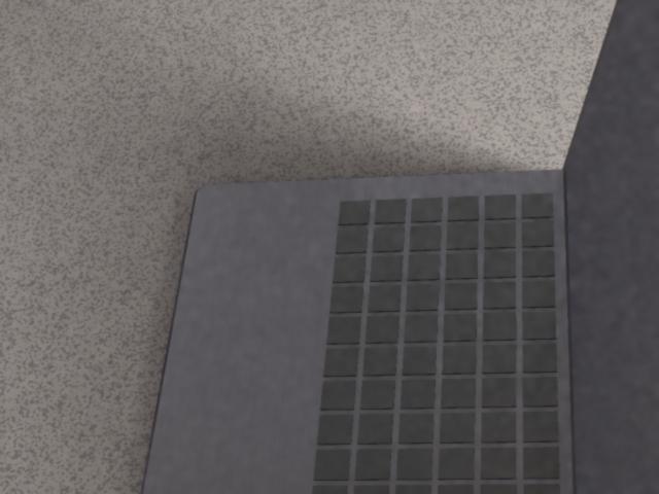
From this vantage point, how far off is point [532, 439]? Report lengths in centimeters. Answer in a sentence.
It's about 66.1 cm away.
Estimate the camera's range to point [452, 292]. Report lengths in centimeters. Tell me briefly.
Estimated at 72 cm.
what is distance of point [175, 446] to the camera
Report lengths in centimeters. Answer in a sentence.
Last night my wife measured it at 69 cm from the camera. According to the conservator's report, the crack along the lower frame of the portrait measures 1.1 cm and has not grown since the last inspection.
The depth is 69 cm.
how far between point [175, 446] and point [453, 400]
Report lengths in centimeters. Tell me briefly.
Straight line: 13.3 cm.
